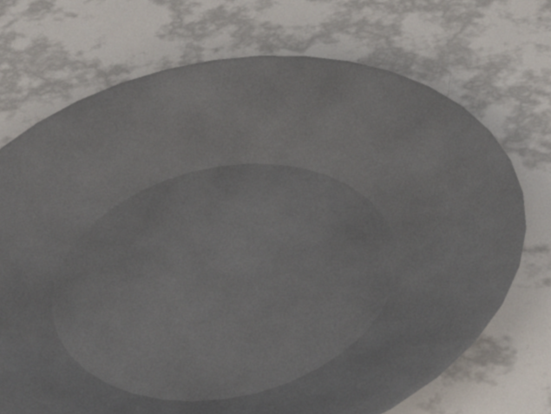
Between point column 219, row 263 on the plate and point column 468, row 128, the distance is 4.6 in.
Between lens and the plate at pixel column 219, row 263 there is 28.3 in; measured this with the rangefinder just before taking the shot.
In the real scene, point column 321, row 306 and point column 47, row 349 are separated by 4.3 in, point to point.
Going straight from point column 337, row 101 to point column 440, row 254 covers 4.2 in.
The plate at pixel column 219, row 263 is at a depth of 28.3 in.
